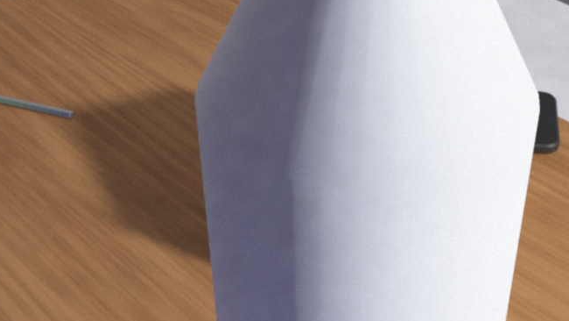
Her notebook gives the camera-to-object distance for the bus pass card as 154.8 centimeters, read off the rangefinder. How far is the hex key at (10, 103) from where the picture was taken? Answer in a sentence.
Seen from the camera, the hex key at (10, 103) lies at a depth of 68.8 centimeters.

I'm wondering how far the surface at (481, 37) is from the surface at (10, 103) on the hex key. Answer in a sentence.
Measured point to point, the surface at (10, 103) on the hex key and the surface at (481, 37) are 54.6 centimeters apart.

